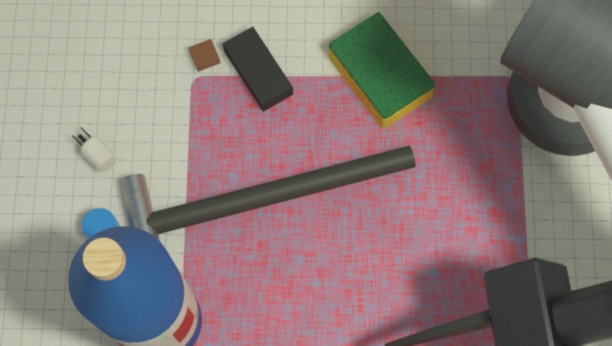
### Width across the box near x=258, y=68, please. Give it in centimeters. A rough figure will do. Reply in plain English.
Maybe 4 cm.

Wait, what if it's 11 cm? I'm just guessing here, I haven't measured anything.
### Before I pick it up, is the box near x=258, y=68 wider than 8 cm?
No

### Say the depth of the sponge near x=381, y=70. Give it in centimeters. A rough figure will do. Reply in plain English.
About 115 cm from the camera.

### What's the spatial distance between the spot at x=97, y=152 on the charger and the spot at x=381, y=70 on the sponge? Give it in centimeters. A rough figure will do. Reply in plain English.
32 cm

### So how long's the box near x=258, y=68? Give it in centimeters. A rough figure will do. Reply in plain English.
It measures roughly 9 cm.

